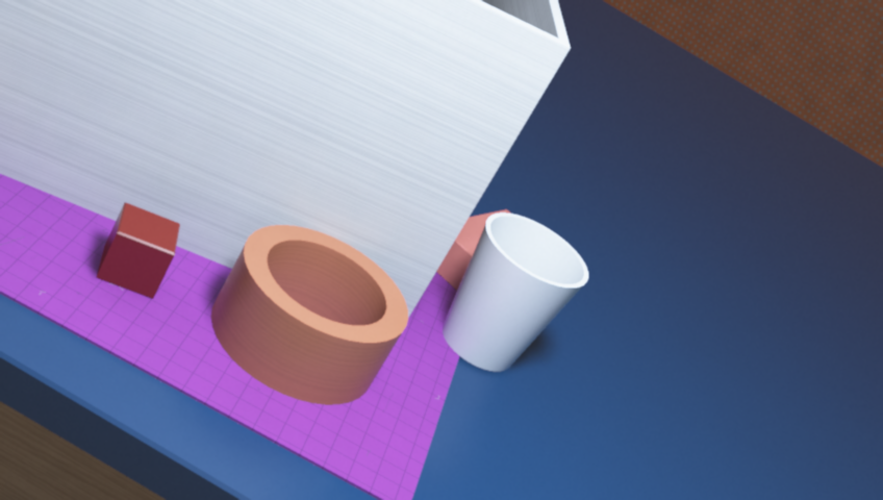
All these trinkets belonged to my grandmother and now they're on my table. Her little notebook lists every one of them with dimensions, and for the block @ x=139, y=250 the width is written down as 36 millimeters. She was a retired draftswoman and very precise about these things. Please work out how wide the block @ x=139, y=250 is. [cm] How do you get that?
Real size ≈ 3.6 cm (from the question)
There's nothing to calculate: the width is 3.6 cm.
